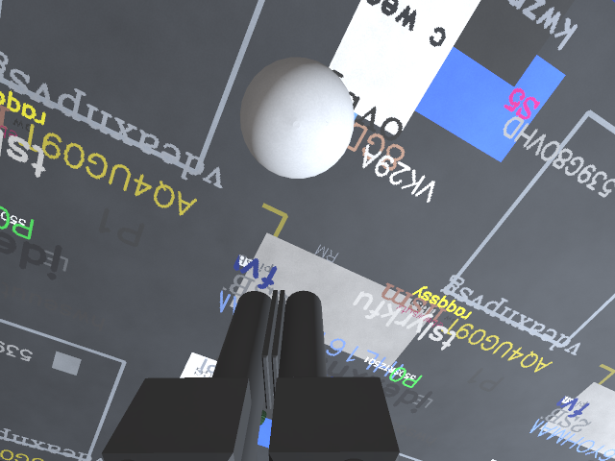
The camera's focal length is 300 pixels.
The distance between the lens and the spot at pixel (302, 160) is 0.142 meters.
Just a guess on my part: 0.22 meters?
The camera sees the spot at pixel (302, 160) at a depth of 0.142 meters.
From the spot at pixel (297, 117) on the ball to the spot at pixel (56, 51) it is 0.153 meters.
